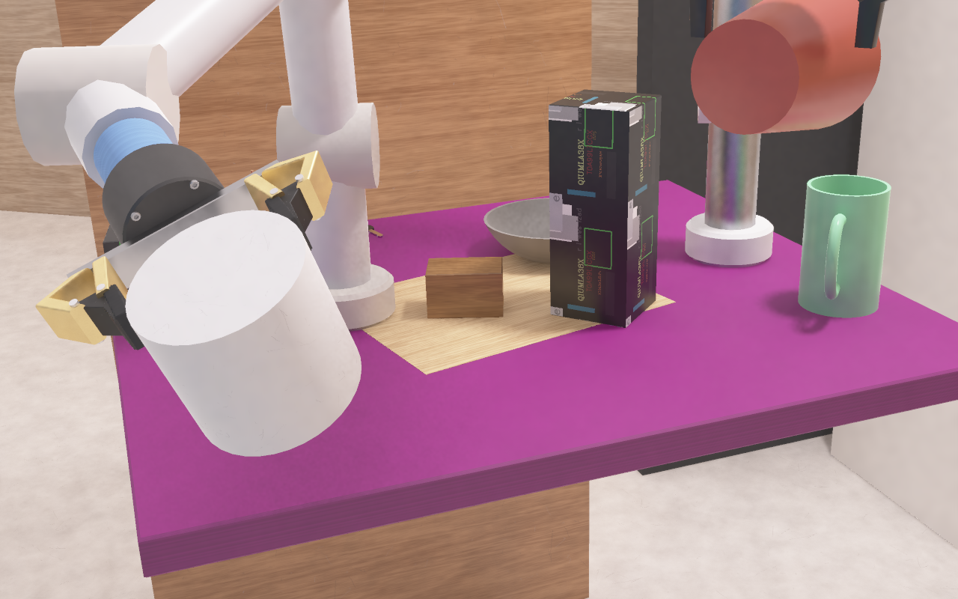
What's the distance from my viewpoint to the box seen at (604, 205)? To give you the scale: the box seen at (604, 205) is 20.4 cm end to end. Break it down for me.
Physical span ≈ 20.4 cm (your figure)
Endpoints: (599, 323), (605, 91)
Span in the image = sqrt((605 - 599)^2 + (323 - 91)^2) = 232 px
Focal length ≈ 1110 px
Depth = focal length * physical span / span in the image = 1110 * 20.4 / 232 = 97.6 cm
